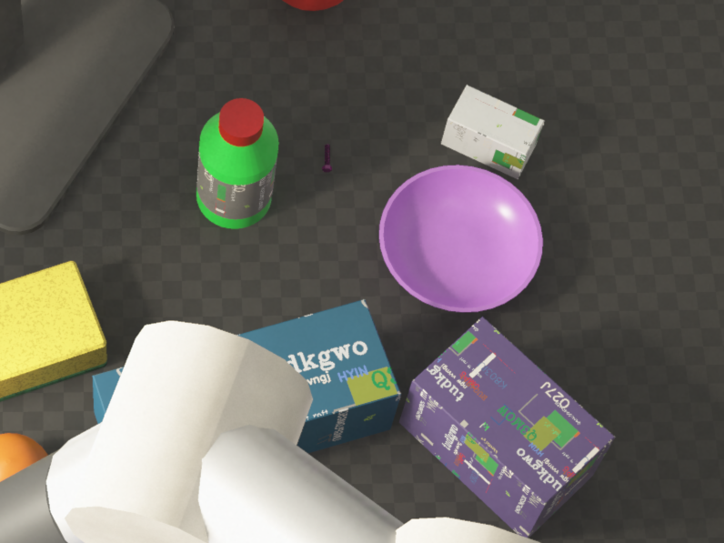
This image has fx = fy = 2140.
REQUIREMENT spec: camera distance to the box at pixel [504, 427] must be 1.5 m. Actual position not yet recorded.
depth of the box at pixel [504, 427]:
1.38 m.
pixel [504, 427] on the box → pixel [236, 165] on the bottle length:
0.25 m.
